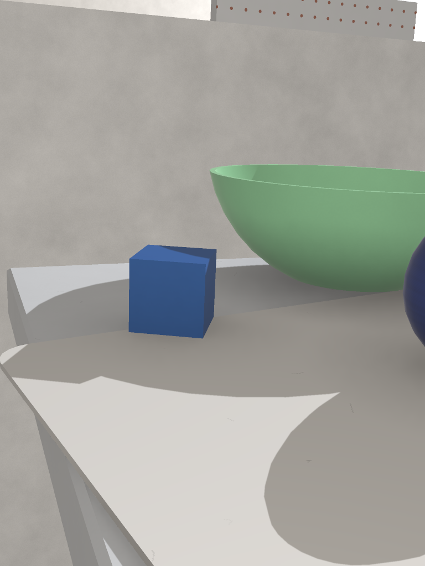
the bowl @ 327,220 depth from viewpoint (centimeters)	28
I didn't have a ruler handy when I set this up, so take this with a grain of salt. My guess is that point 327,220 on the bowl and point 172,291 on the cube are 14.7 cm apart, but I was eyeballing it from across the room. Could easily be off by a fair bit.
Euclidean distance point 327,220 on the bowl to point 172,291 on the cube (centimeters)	8.1
